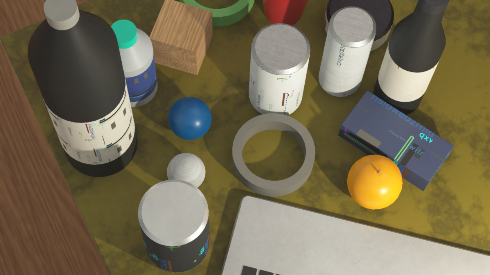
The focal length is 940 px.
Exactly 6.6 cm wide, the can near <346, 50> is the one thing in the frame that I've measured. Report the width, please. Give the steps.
Actual size = 6.6 cm (your figure)
No estimate is needed, so the answer is 6.6 cm.
